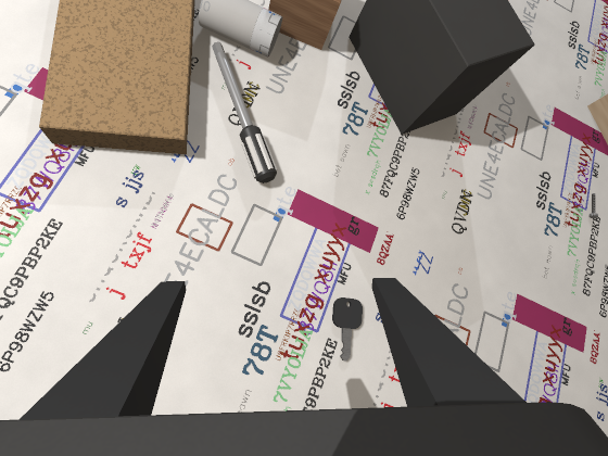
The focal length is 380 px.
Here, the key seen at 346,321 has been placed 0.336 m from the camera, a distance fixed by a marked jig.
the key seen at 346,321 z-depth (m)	0.336
